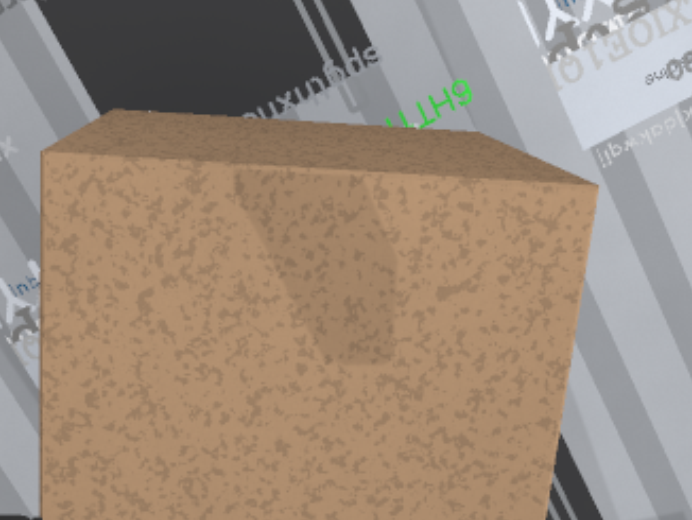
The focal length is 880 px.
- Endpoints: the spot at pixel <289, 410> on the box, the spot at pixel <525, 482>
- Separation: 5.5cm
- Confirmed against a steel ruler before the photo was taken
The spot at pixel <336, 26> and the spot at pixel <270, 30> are 2cm apart.
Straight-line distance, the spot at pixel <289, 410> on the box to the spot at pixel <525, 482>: 5.5cm.
